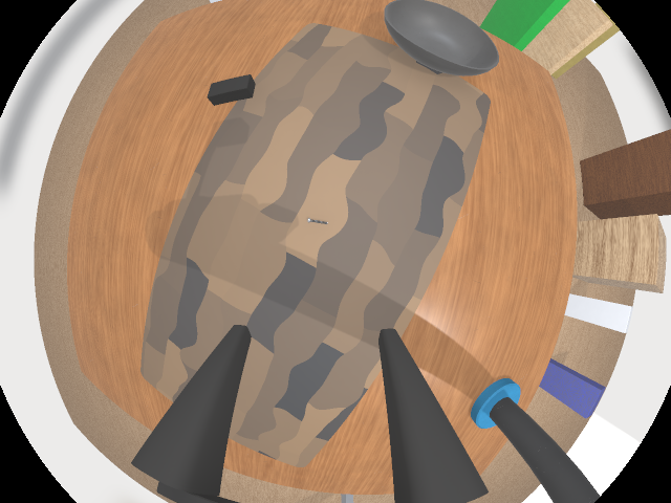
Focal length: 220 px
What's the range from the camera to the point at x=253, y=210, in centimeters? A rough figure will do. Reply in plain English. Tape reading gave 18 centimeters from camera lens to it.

The point at x=253, y=210 has a depth from the camera of 18 centimeters.

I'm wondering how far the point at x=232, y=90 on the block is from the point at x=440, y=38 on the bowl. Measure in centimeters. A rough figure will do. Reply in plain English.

Going straight from the point at x=440, y=38 on the bowl to the point at x=232, y=90 on the block covers 26 centimeters.

